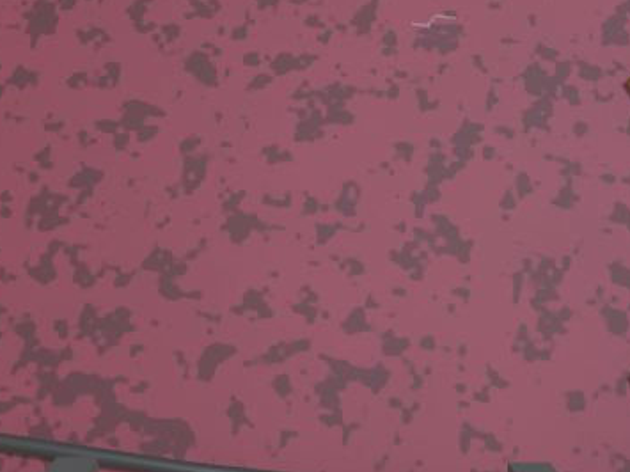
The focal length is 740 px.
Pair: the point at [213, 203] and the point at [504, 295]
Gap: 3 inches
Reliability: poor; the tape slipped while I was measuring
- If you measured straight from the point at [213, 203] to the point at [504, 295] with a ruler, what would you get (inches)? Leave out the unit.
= 2.4
